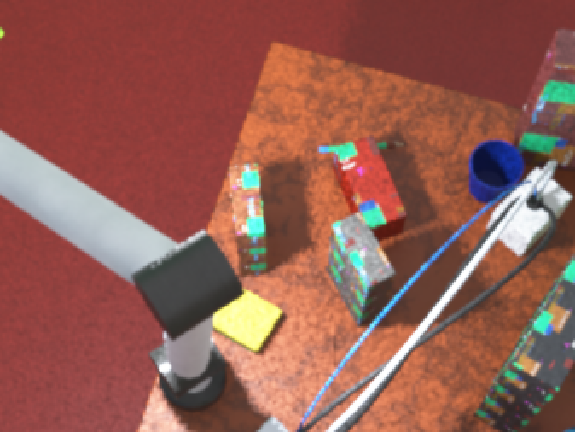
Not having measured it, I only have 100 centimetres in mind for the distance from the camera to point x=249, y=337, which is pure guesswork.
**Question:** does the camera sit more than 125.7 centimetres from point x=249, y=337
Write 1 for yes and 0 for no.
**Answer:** 1

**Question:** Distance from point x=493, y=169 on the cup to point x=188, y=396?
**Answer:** 53.7 centimetres or so.

